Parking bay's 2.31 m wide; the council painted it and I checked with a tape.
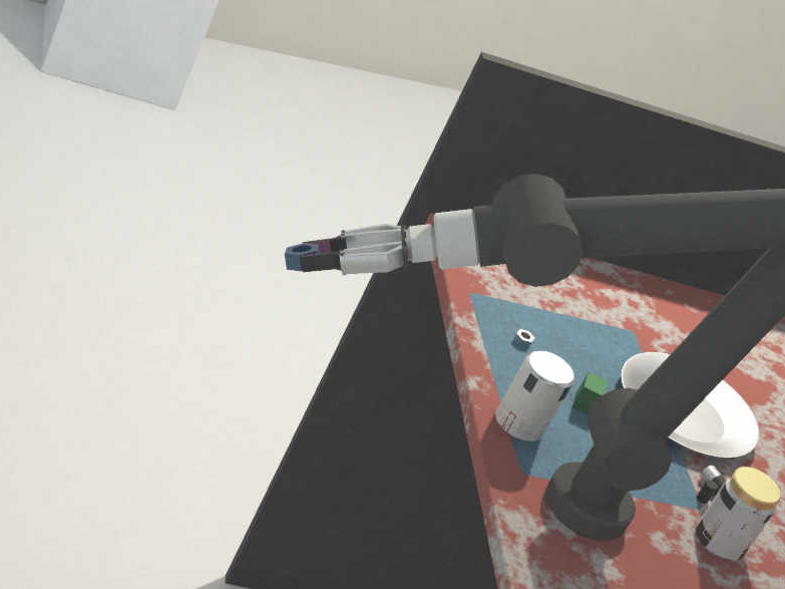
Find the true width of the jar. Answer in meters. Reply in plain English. That'd be about 0.07 m.
